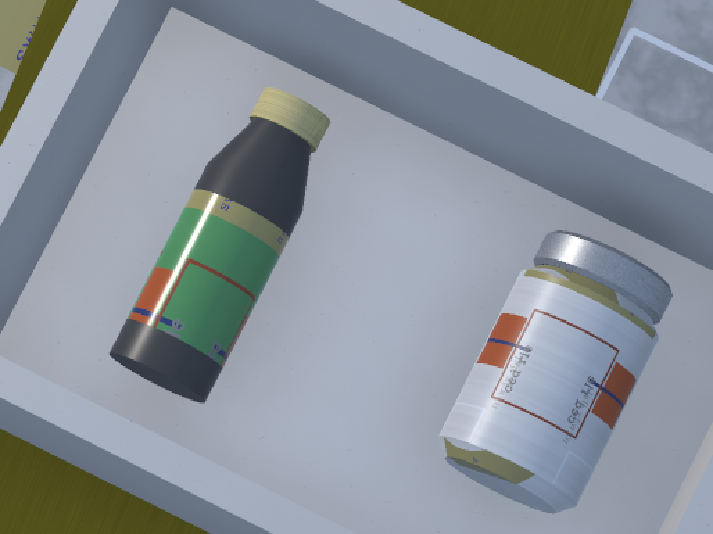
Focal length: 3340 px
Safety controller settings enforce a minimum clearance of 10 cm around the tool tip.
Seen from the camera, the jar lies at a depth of 129 cm.
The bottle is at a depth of 131 cm.
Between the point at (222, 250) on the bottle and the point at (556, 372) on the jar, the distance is 14 cm.
